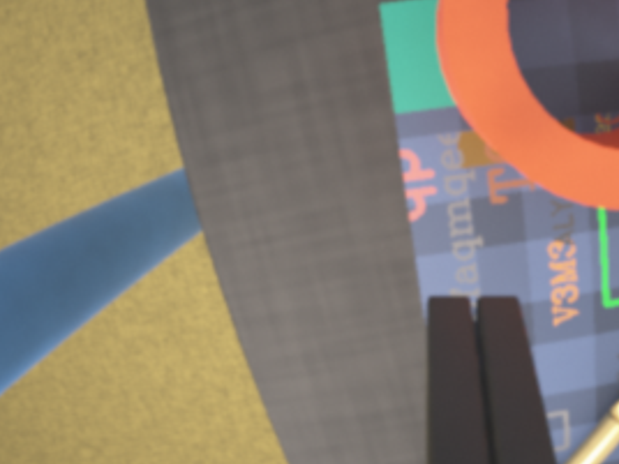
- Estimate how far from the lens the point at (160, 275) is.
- 122.3 centimetres from the camera.
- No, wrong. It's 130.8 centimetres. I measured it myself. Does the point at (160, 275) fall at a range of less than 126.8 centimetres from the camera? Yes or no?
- No.
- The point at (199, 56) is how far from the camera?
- That's 22 centimetres.
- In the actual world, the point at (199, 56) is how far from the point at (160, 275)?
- 114.3 centimetres
